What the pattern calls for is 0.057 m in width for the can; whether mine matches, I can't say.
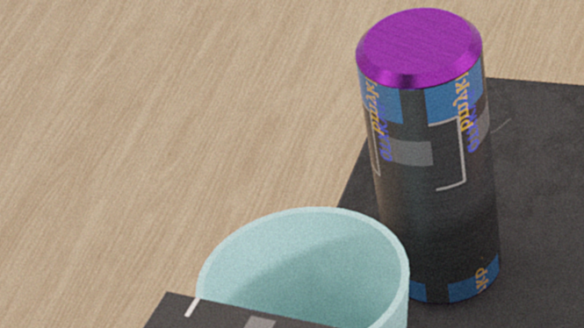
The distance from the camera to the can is 0.722 m.
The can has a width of 0.052 m.
